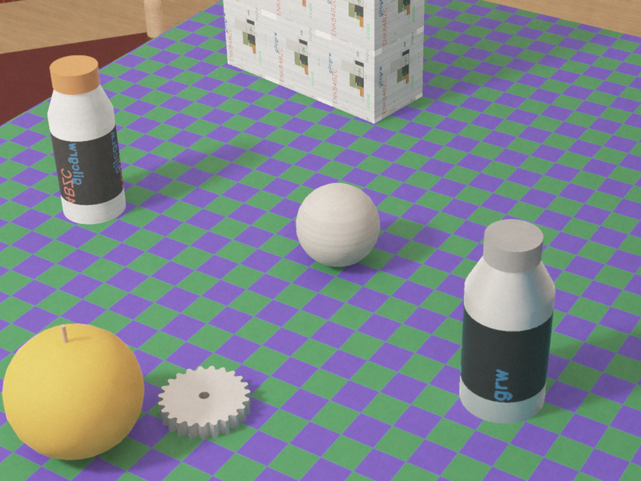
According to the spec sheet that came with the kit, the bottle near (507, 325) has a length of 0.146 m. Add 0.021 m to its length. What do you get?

0.167 m

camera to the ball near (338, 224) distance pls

Roughly 0.987 m

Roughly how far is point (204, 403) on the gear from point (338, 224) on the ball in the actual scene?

Roughly 0.19 m

